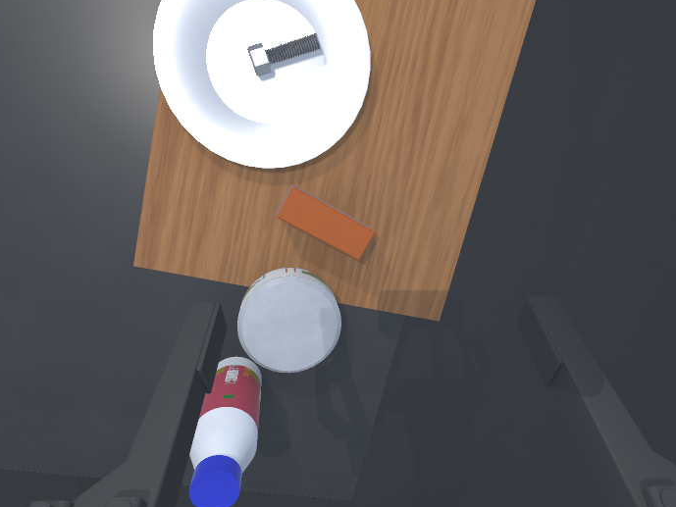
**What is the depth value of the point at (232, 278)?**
About 13.8 in.

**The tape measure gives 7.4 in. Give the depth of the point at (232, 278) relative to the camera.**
7.4 in.

